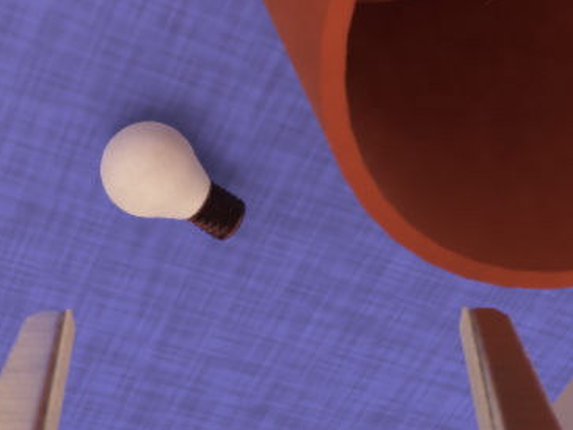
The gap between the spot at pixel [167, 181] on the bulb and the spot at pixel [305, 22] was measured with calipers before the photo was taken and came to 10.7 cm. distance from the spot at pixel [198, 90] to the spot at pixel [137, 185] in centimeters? approximately 3.1 cm
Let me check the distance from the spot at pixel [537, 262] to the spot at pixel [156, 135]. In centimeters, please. approximately 10.9 cm
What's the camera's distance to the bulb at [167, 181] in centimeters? approximately 22.4 cm
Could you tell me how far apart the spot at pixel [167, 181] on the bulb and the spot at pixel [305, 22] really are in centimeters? 10.7 cm
